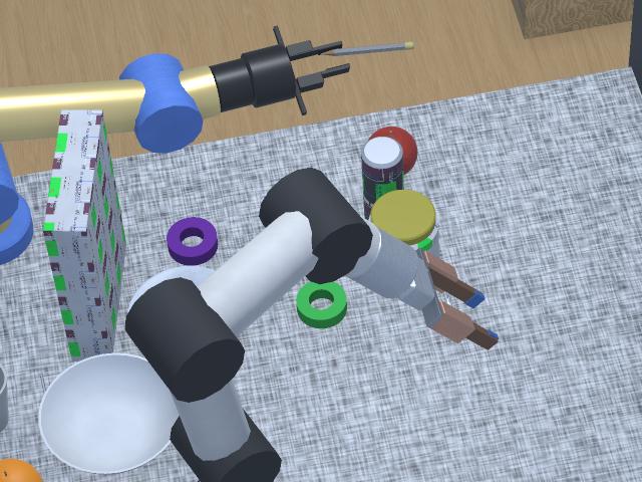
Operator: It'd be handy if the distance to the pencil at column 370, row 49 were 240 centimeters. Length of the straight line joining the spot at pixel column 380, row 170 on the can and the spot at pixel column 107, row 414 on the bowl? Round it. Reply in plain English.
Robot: Looks like 46 centimeters.
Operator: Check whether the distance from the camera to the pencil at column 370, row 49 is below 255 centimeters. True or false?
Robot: false
